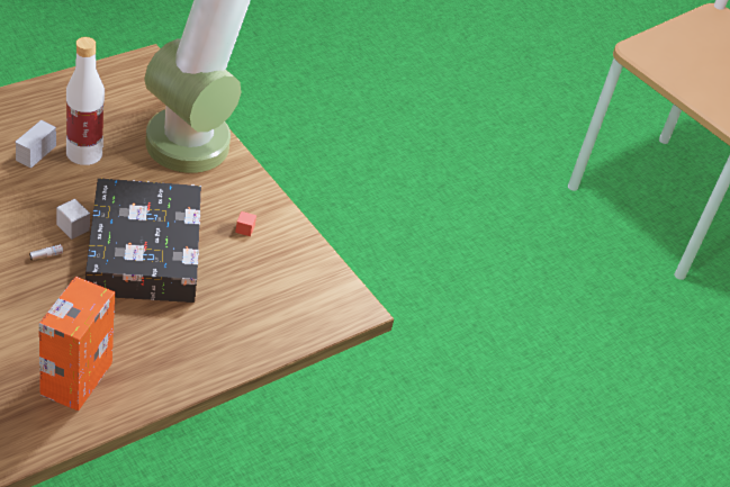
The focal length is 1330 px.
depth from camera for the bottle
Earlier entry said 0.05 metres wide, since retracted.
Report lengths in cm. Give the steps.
Physical span ≈ 5.7 cm
Edges: (66, 101), (102, 101)
Span in pixels = 102 − 66 = 36 px
Distance = focal length × physical span ÷ span in pixels = 1330 × 5.7 ÷ 36 = 210.6 cm
